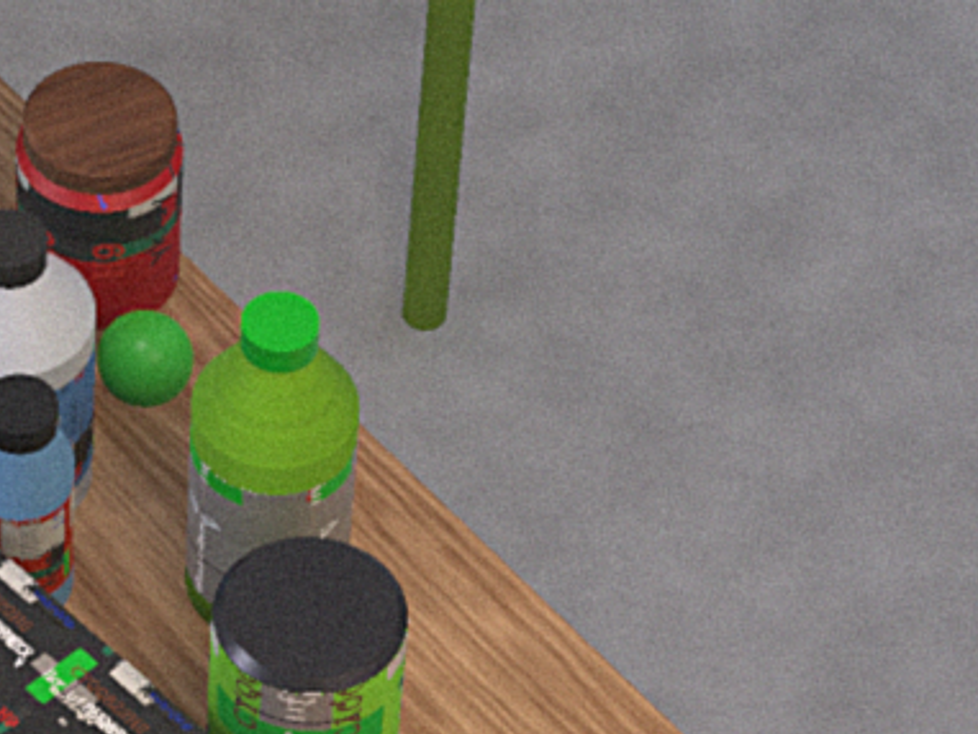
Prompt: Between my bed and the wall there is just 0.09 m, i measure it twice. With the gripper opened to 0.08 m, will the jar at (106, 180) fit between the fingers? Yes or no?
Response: Yes.

